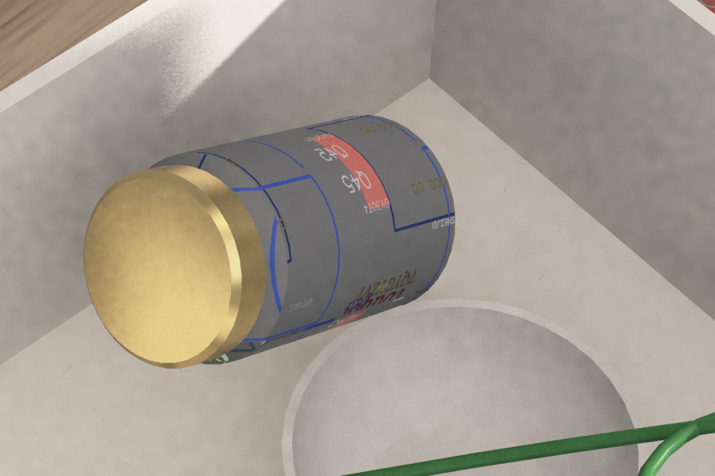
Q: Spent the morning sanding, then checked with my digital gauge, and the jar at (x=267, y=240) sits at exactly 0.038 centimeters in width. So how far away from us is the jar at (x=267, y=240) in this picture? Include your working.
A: 0.038 centimeters can't be right, so I'll go by the picture.
Physical span ≈ 5.9 cm
Endpoints: (244, 139), (294, 340)
Span in pixels = sqrt((294 - 244)^2 + (340 - 139)^2) = 207 px
Focal length ≈ 2530 px
Depth = focal length * physical span / span in pixels = 2530 * 5.9 / 207 = 72.1 cm
